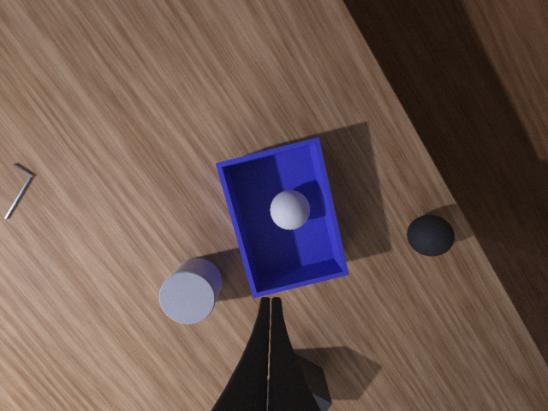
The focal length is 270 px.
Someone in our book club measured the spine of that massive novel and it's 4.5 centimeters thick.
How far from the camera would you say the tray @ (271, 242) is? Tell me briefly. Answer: The camera is 29.6 centimeters from the tray @ (271, 242).
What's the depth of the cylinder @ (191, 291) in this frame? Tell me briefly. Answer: 26.3 centimeters from the camera.
